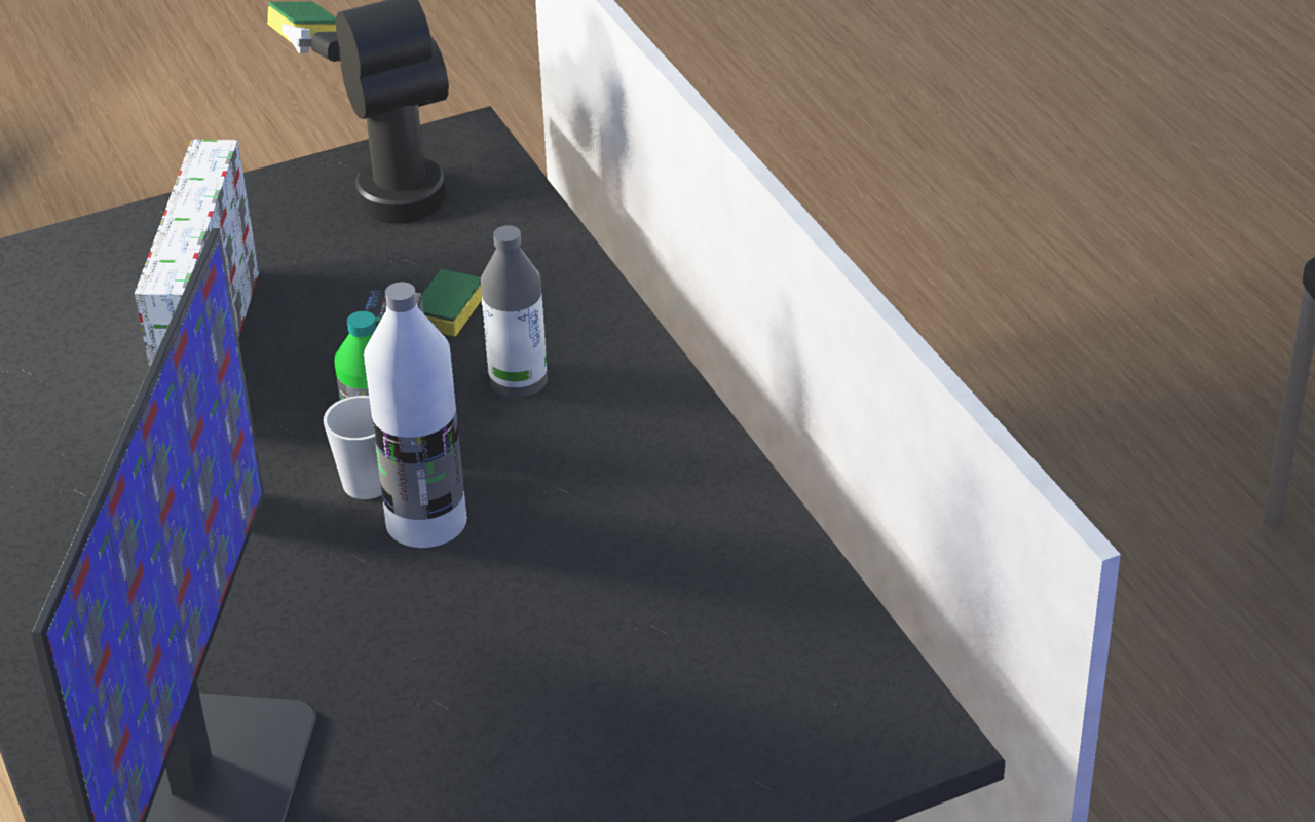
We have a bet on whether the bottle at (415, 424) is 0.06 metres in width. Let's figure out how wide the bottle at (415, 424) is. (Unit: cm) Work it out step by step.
Distance: about 258.2 cm
Edge pixels: (373, 419), (455, 410)
Span in pixels = sqrt((455 - 373)^2 + (419 - 410)^2) = 82 px
Focal length: about 2490 px
True span = distance * span in pixels / focal length = 258.2 * 82 / 2490 = 8.5 cm
